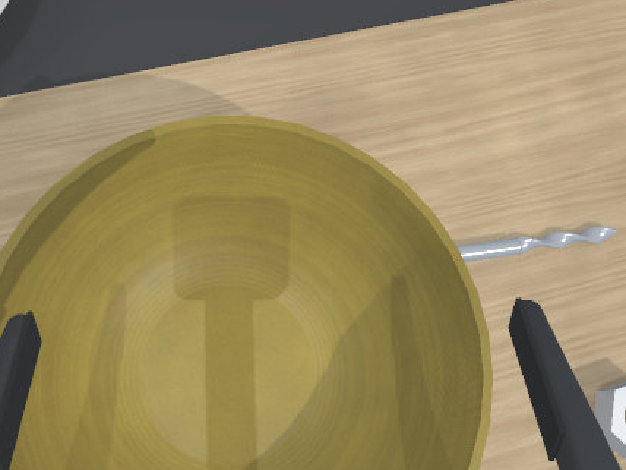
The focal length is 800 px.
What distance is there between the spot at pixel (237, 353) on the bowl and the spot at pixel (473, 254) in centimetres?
In the real scene, the spot at pixel (237, 353) on the bowl and the spot at pixel (473, 254) are separated by 9.6 cm, point to point.
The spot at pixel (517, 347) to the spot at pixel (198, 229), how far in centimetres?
The Euclidean distance from the spot at pixel (517, 347) to the spot at pixel (198, 229) measures 16.1 cm.
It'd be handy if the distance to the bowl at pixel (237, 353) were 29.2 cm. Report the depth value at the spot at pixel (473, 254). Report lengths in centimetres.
The spot at pixel (473, 254) sits 30.5 cm from the camera.
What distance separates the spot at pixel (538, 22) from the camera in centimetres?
Seen from the camera, the spot at pixel (538, 22) lies at a depth of 34 cm.
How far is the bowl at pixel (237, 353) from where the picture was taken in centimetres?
The distance from the camera to the bowl at pixel (237, 353) is 28.4 cm.
